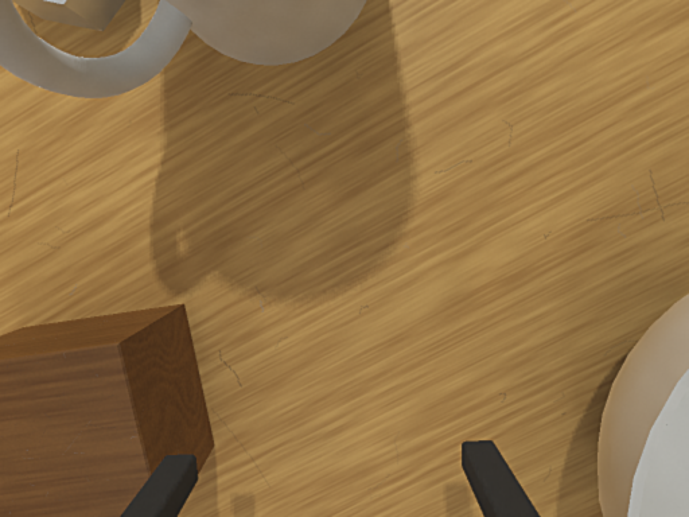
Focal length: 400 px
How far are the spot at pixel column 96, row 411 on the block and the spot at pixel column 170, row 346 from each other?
Approximately 3.1 centimeters.

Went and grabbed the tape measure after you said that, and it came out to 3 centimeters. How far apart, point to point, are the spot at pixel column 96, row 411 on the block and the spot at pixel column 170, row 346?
I get 3 centimeters.

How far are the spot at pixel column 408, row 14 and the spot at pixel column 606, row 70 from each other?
It comes to 7.3 centimeters.

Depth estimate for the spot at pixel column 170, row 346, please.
The depth is 13.9 centimeters.

